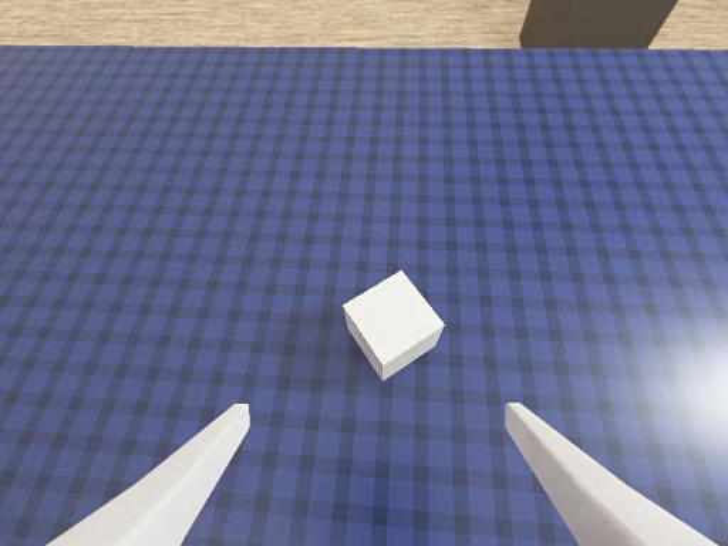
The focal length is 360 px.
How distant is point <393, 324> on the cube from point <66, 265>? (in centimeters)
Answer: They're about 29.5 cm apart.
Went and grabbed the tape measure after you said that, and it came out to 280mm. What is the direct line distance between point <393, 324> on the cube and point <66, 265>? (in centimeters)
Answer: It comes to 28 cm.
